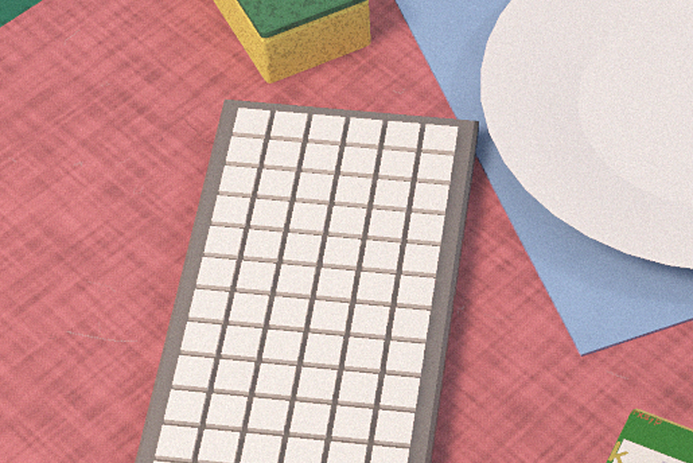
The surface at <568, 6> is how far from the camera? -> Approximately 103cm
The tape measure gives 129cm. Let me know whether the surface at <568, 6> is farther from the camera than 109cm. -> Yes
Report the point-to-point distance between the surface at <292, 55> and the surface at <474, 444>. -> Approximately 31cm
